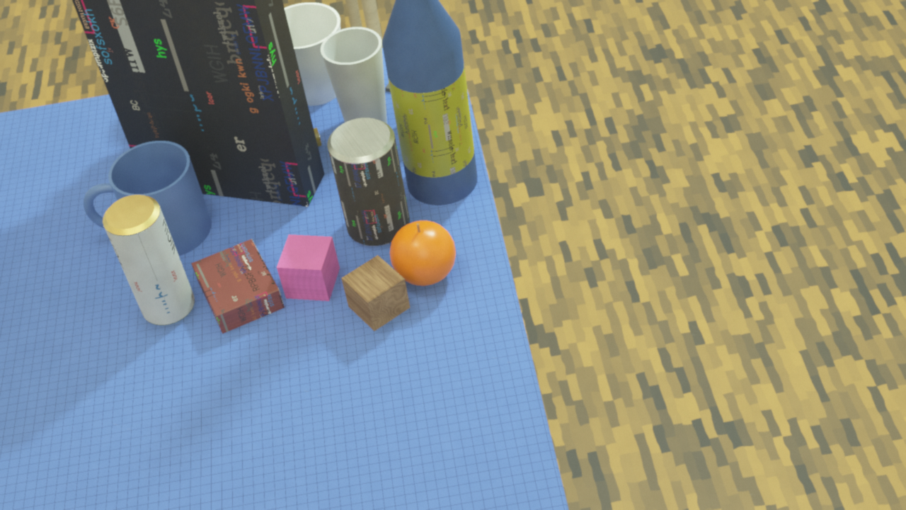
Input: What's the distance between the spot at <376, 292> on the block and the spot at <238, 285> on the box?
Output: approx. 14.6 cm
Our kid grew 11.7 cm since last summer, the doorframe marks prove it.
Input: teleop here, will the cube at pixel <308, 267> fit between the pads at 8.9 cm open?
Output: yes
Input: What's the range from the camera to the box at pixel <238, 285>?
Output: approx. 118 cm
